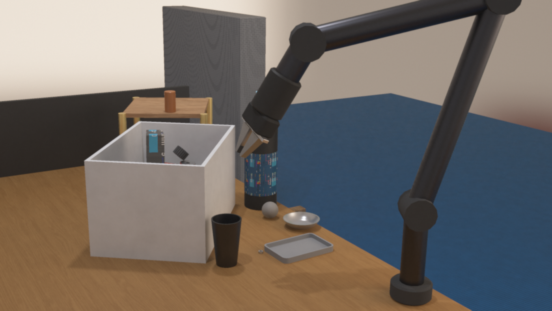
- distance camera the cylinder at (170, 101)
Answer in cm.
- 182.4 cm
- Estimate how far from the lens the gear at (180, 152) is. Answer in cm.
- 168 cm
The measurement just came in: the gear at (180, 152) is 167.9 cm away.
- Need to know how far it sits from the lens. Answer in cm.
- 167.9 cm
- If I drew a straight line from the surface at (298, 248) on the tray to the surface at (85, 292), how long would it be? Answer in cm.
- 48.2 cm
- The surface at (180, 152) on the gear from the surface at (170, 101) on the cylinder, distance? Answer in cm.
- 20.8 cm
